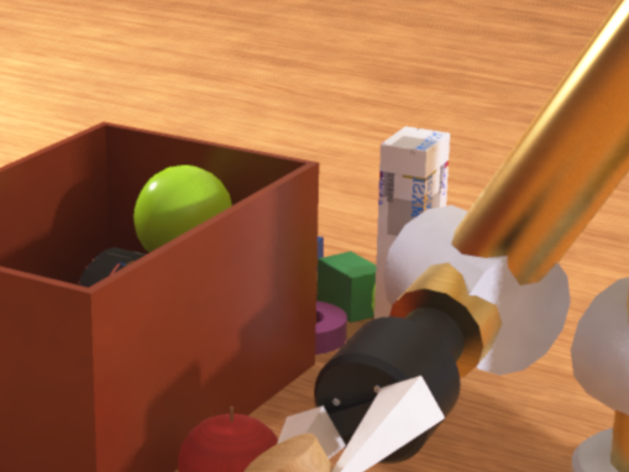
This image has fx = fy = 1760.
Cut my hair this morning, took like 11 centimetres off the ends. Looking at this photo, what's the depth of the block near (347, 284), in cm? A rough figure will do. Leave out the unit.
147
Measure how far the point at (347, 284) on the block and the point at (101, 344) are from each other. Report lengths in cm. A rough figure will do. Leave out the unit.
39
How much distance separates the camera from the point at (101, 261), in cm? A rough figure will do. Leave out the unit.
137
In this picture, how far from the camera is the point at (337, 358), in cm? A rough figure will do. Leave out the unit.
111
